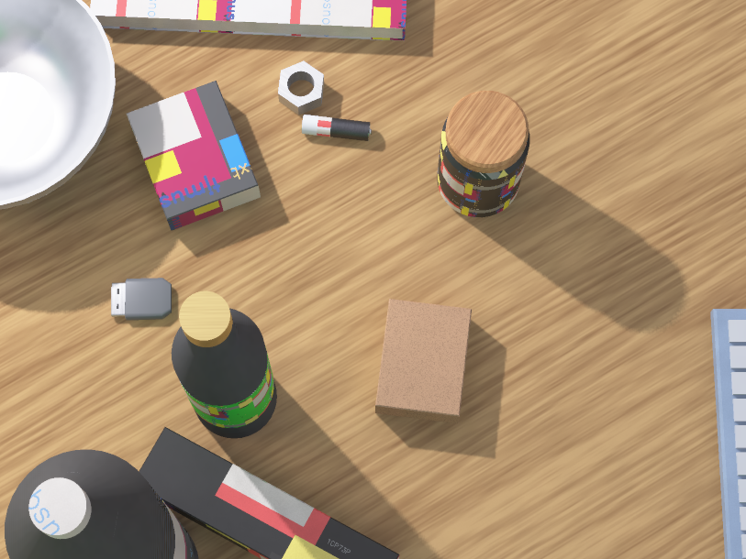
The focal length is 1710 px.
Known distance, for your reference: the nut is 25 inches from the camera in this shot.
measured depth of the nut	25 inches
